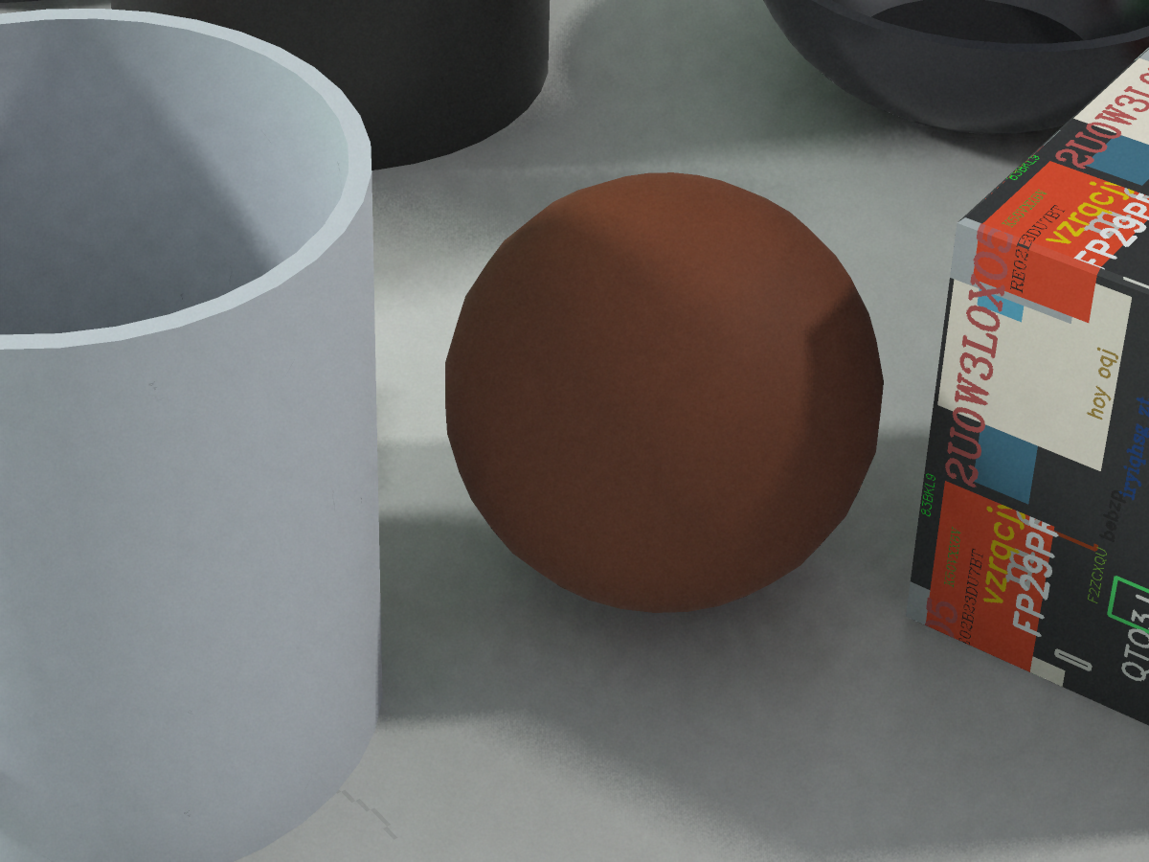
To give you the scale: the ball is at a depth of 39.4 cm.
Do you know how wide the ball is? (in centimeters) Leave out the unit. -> 6.5
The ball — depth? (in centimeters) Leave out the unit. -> 39.4
